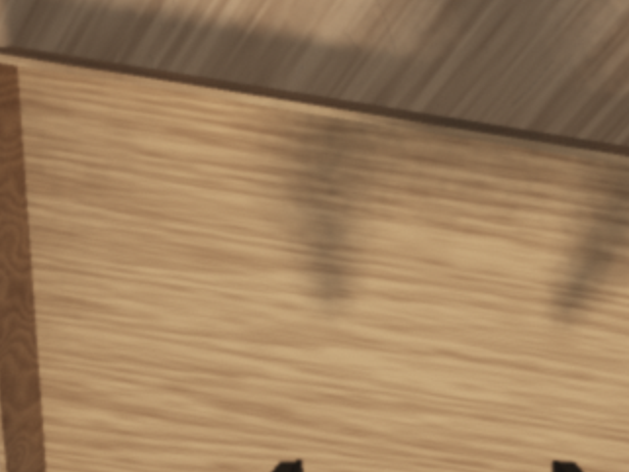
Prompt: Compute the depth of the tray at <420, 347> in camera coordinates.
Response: 0.192m

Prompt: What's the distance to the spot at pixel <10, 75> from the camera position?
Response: 0.189m

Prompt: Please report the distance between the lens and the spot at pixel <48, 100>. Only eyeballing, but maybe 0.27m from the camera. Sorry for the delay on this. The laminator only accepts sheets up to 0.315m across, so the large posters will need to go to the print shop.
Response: 0.192m

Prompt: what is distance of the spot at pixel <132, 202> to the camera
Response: 0.197m

